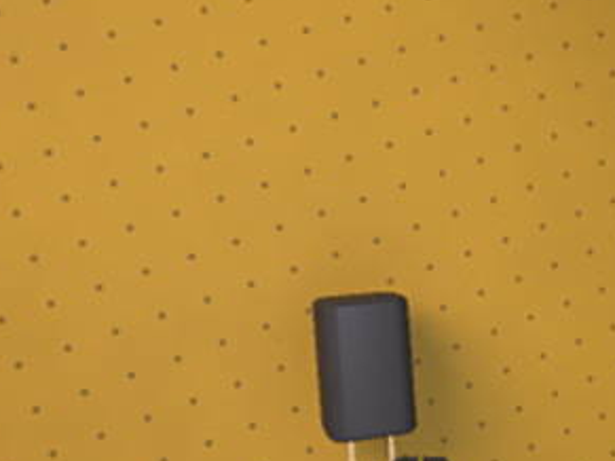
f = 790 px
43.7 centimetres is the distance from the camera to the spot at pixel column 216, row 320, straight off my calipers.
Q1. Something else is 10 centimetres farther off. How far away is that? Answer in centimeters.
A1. 53.7 centimetres

